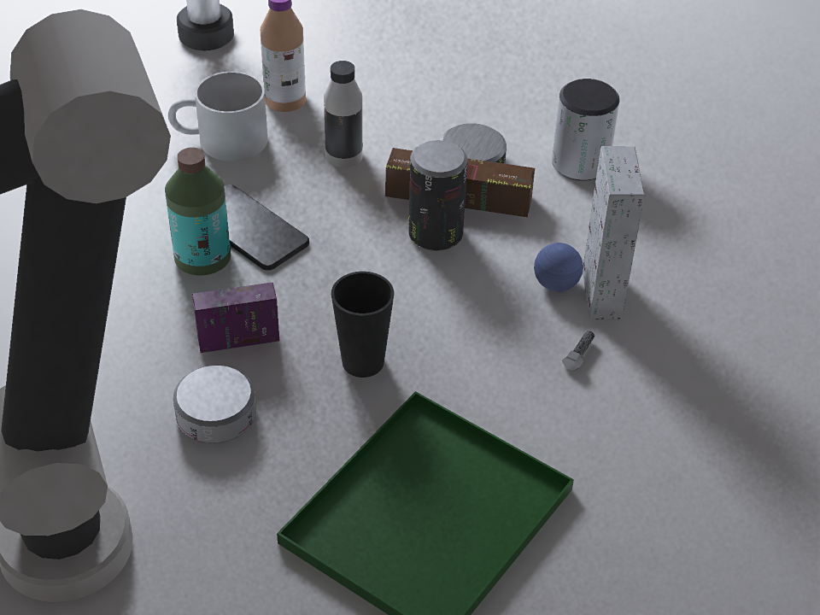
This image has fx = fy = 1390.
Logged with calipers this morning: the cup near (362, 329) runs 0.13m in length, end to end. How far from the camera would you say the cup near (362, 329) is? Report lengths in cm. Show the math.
Actual span: about 13.0 cm, as given
Edges: (362, 272), (362, 377)
Span in pixels = 377 - 272 = 105 px
Distance from the camera = focal length * actual span / span in pixels = 1390 * 13.0 / 105 = 172.1 cm
